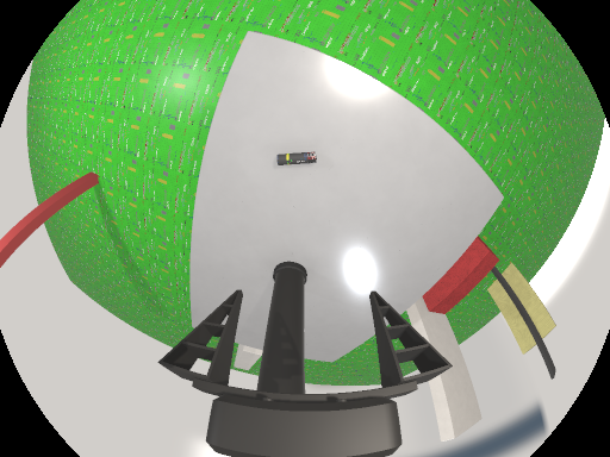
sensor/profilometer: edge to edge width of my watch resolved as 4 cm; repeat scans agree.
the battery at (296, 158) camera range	34.1 cm
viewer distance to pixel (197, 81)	80.6 cm
